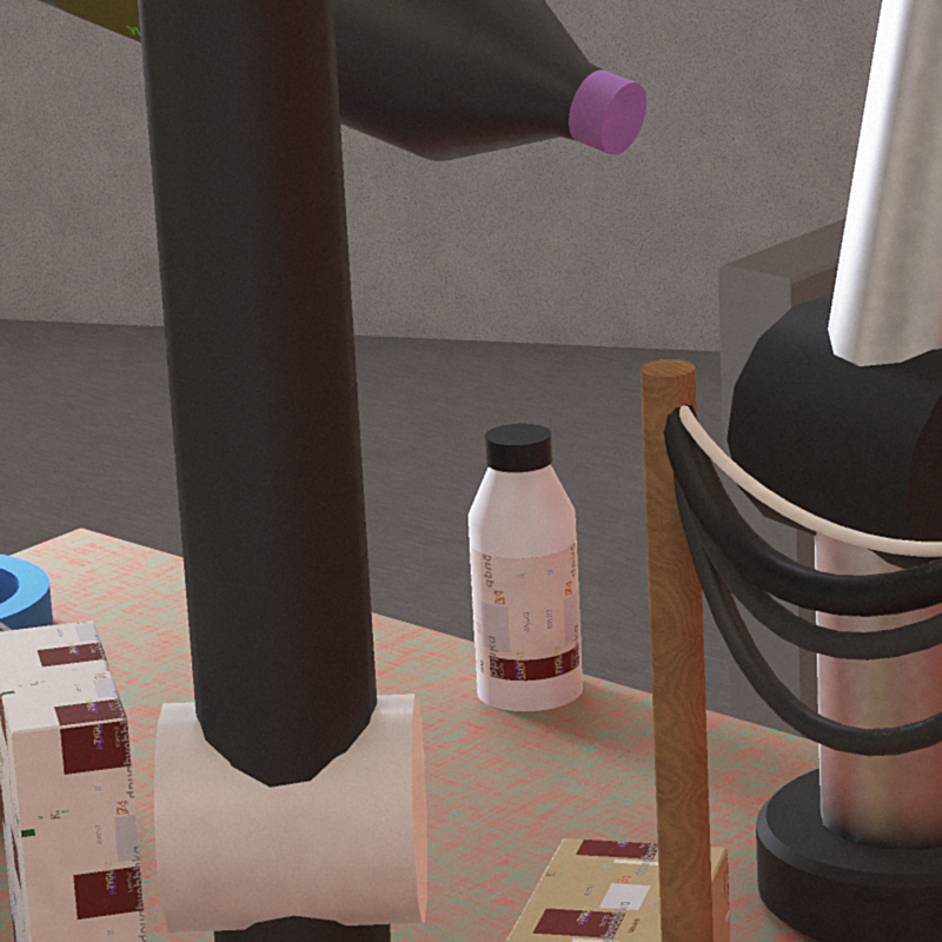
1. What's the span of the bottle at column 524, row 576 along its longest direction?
0.13 metres.
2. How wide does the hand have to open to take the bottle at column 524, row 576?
0.05 metres.
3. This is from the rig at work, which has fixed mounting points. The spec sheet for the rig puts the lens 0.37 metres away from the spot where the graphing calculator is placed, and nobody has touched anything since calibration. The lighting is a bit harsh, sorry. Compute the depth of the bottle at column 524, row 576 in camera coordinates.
1.79 metres.
